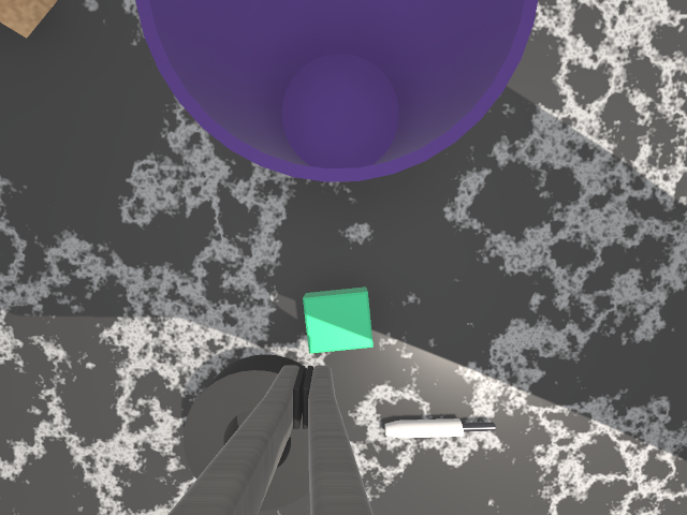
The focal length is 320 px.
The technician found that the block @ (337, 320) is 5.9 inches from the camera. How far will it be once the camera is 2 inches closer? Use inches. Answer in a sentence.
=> It works out to 3.9 inches.
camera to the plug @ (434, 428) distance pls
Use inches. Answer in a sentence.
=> Along the camera's viewing axis, the plug @ (434, 428) is 6.4 inches out.
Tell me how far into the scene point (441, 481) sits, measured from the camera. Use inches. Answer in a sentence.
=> The camera is separated from point (441, 481) by 6.8 inches.
